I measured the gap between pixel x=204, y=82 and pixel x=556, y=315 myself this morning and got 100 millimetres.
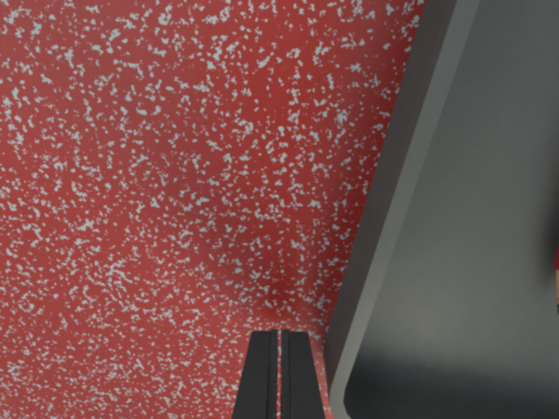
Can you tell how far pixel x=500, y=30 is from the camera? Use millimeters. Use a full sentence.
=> In camera coordinates, pixel x=500, y=30 has a depth of 66 millimetres.
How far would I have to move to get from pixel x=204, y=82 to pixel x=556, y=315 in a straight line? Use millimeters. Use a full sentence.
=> Measured point to point, pixel x=204, y=82 and pixel x=556, y=315 are 100 millimetres apart.
